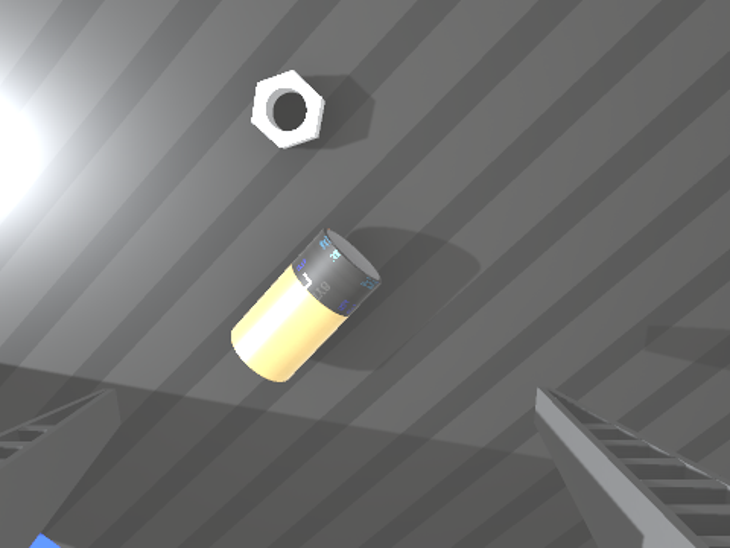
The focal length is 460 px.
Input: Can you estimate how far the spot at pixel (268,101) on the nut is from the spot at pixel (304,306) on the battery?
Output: 83 mm
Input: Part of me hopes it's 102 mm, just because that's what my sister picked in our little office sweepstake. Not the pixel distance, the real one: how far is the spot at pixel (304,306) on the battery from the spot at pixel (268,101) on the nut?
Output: 83 mm
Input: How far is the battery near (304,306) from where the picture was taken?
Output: 181 mm
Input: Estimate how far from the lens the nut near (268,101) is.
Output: 183 mm
